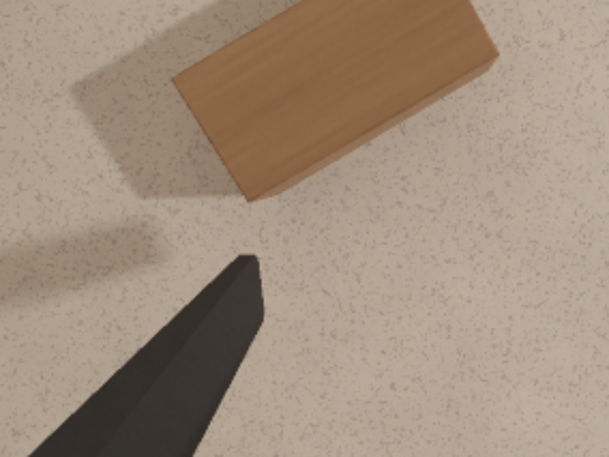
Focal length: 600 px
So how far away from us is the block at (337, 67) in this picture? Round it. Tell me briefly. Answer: Roughly 0.17 metres.
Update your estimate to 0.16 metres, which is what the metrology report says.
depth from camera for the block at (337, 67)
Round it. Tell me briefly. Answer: Using the given value, 0.16 metres.
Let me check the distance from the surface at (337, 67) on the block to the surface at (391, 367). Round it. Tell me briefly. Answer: I get 0.1 metres.
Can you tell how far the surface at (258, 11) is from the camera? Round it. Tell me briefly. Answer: It's 0.2 metres away.
